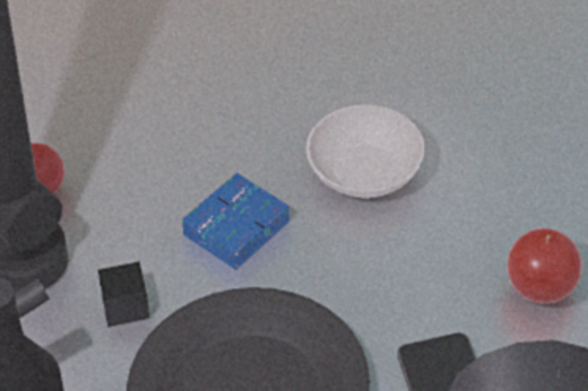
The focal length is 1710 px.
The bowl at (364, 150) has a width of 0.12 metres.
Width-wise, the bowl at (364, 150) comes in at 0.12 metres.
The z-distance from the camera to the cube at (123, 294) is 1.61 metres.
